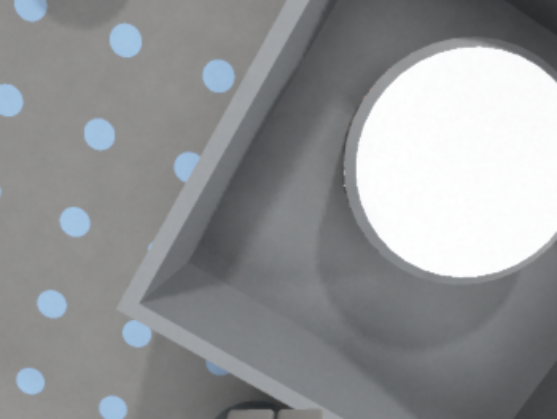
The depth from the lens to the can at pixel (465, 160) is 16.5 cm.
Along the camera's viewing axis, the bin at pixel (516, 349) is 20.6 cm out.
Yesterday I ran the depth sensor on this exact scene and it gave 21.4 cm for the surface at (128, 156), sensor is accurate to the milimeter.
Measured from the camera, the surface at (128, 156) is 21.4 cm away.
